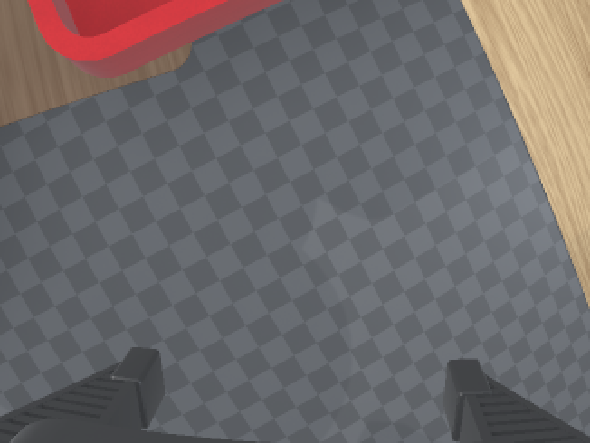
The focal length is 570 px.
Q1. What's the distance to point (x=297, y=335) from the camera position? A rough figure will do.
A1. 19 cm

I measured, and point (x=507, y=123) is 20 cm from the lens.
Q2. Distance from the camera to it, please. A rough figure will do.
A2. 20 cm

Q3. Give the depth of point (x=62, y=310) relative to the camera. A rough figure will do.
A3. 18 cm

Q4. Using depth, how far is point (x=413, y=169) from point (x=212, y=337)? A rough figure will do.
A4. 9 cm

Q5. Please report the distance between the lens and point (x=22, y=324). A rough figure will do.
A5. 18 cm

